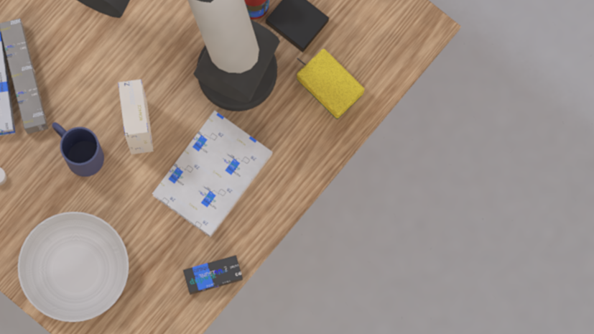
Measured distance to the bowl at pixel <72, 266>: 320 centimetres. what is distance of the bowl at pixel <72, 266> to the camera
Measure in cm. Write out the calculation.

Depth = 320.0 cm, as given
No estimate is needed, so the answer is 320.0 cm.
